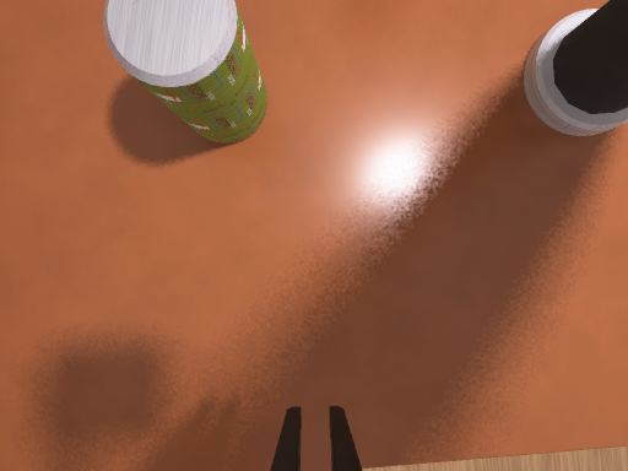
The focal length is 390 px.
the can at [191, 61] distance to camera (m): 0.188
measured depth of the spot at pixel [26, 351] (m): 0.312
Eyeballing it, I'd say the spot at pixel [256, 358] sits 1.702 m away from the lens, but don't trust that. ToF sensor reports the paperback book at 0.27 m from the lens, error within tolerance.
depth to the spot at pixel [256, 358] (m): 0.309
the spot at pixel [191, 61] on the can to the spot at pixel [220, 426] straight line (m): 0.263
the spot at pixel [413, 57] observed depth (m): 0.309
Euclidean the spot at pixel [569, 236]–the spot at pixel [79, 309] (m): 0.389
